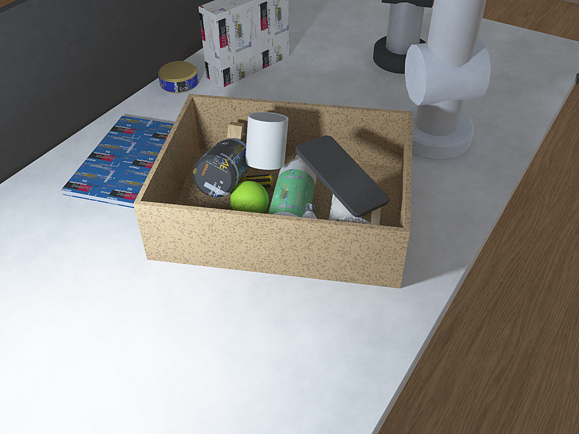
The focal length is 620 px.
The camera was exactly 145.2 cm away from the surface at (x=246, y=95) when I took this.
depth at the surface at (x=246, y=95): 145.2 cm.
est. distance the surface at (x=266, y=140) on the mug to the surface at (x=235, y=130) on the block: 11.5 cm.
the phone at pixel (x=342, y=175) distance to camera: 105.7 cm.
